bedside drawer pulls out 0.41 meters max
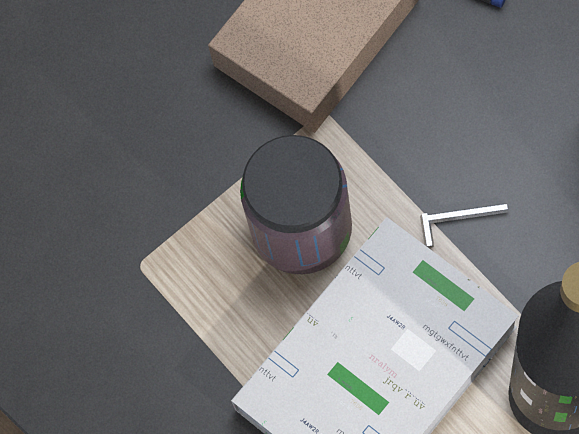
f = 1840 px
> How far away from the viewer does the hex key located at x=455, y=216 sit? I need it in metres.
1.51 meters
